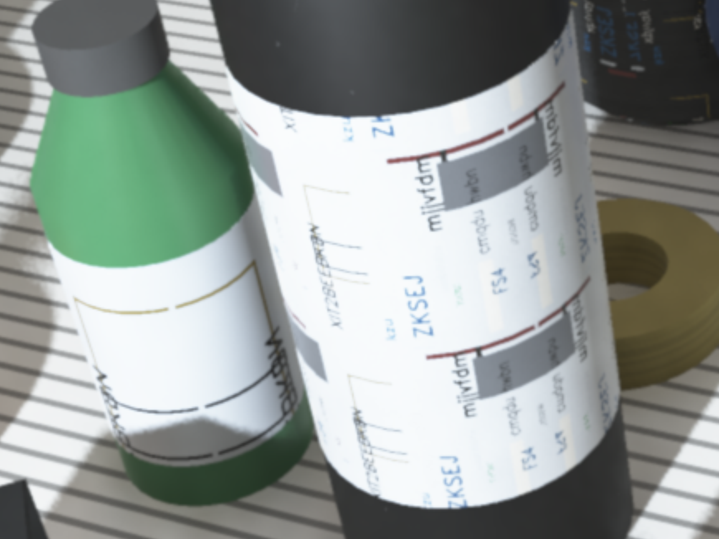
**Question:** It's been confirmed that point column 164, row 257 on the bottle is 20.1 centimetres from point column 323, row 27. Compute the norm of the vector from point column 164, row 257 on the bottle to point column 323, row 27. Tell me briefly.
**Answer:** Straight line: 20.1 centimetres.

